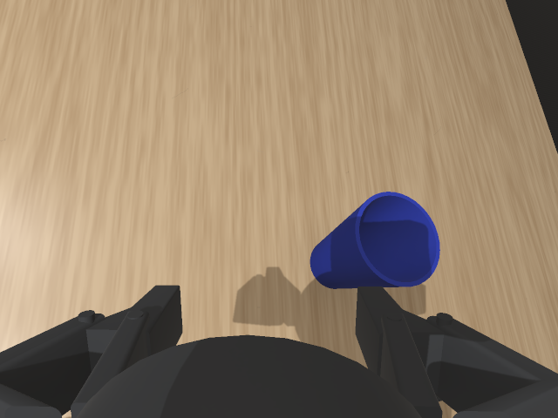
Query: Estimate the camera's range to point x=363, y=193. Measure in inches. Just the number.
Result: 14.5
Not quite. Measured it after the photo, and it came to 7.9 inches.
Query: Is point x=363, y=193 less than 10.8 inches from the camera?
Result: yes
